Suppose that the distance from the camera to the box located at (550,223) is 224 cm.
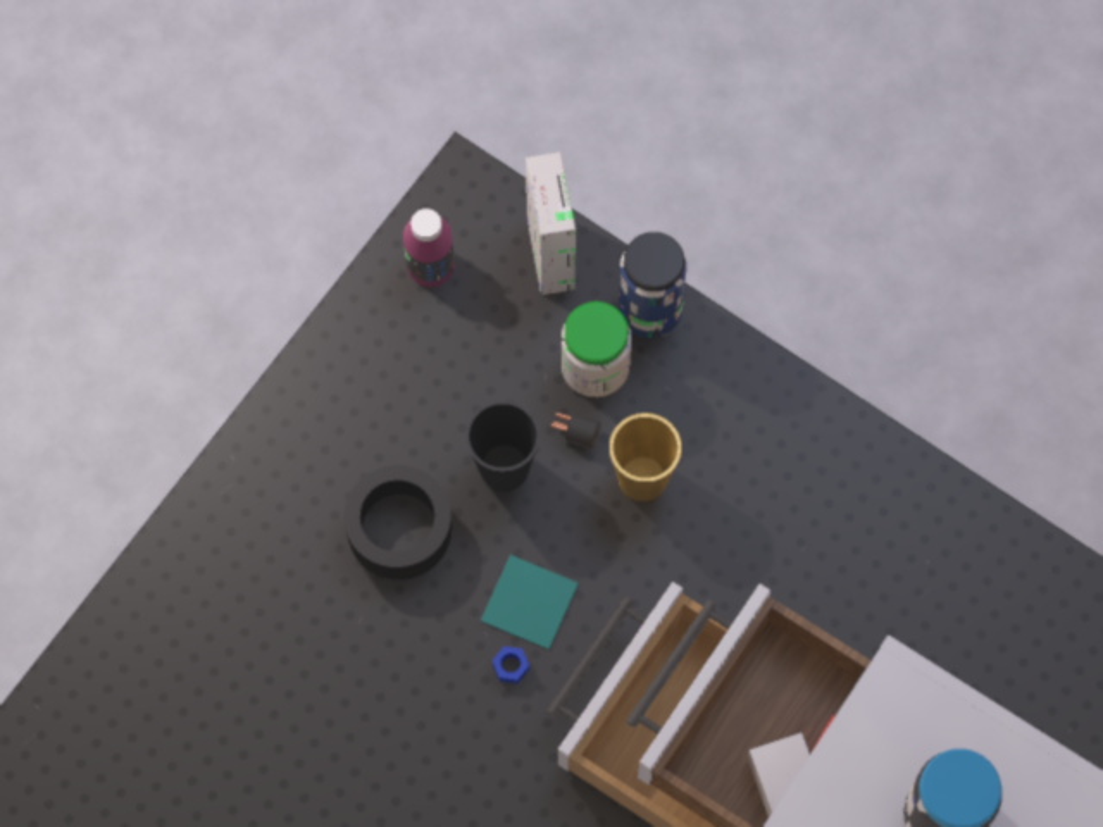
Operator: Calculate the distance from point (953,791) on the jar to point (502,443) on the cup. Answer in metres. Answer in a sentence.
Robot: It comes to 0.52 meters.
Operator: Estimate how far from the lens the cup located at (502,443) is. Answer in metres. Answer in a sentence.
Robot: It's 2.31 meters away.
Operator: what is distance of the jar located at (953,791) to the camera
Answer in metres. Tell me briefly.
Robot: Depth: 1.94 meters.
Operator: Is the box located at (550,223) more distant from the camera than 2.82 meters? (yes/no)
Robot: no
